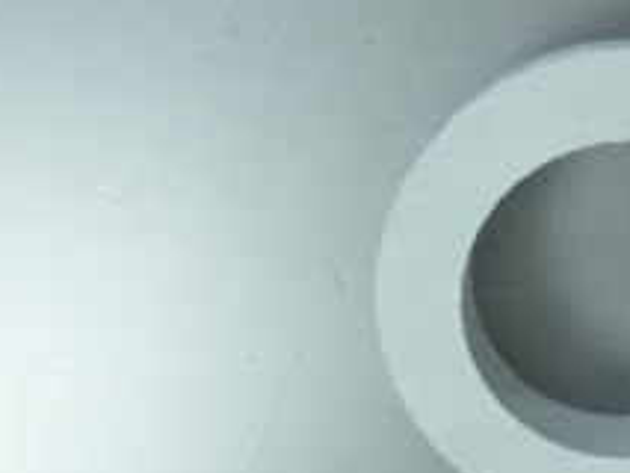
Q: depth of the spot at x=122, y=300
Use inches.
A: 10.9 inches
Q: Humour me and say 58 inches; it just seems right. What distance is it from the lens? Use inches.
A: 10.9 inches
